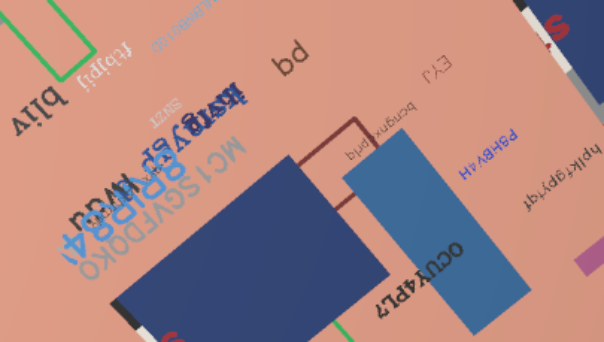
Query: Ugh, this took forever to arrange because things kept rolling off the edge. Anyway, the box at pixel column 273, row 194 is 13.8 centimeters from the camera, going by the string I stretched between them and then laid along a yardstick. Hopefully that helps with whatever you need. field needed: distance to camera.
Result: 13.8 centimeters.
